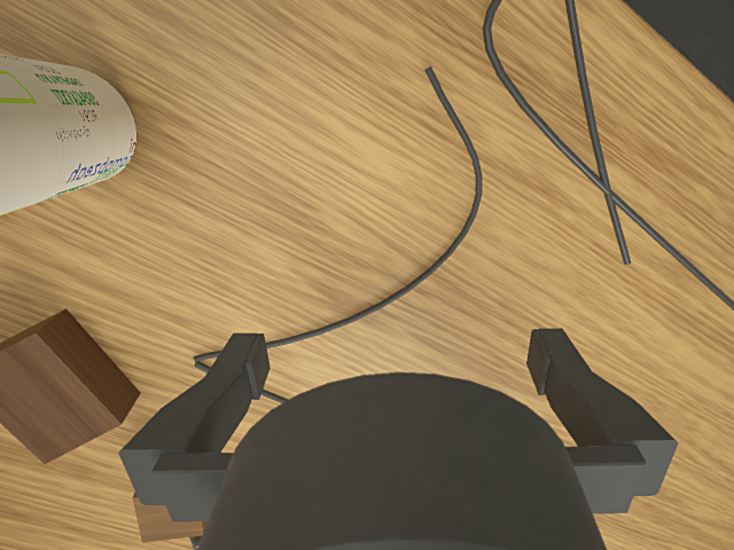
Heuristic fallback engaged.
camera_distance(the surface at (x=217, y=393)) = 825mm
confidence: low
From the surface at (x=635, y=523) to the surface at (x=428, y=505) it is 420mm.
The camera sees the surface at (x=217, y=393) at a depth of 139mm.
